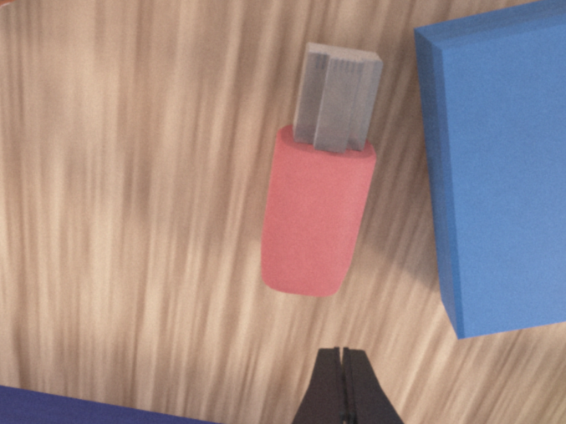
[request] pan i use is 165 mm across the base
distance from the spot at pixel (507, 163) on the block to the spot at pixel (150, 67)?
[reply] 61 mm
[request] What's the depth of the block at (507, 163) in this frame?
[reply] 87 mm
